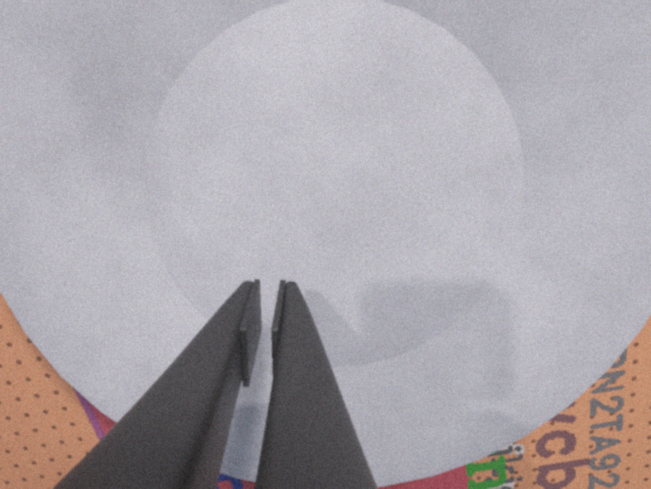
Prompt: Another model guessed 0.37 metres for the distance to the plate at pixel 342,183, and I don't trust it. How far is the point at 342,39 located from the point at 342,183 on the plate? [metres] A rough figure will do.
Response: about 0.04 metres

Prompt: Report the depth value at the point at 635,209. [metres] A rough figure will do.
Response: about 0.13 metres

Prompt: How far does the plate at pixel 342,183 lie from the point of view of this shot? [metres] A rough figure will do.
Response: about 0.14 metres

